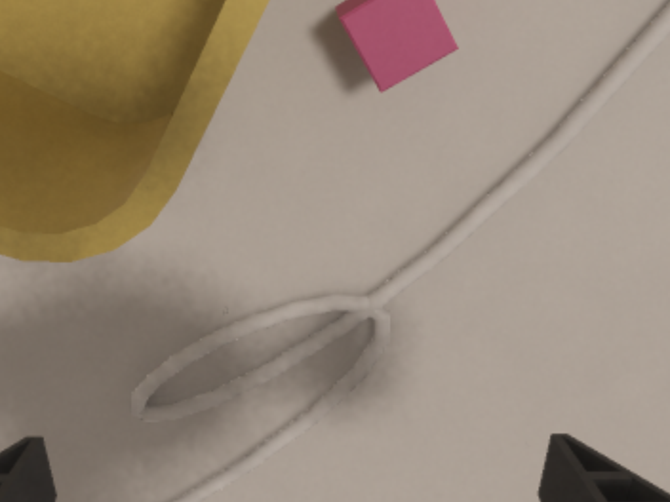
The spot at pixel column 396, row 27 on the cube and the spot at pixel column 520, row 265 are 98 millimetres apart.
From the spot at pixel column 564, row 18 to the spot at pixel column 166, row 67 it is 114 millimetres.
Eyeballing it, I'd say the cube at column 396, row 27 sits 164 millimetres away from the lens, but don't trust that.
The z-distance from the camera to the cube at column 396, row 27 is 160 millimetres.
